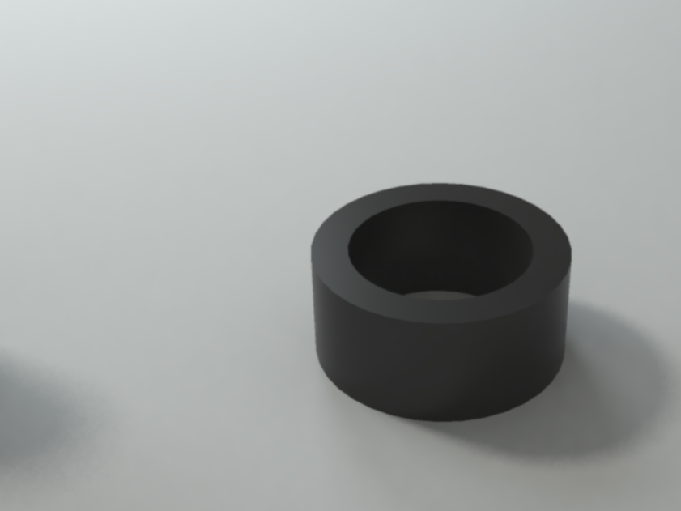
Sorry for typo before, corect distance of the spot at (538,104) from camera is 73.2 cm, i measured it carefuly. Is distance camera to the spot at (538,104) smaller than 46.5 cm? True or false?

false

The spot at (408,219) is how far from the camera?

The depth of the spot at (408,219) is 55.3 cm.

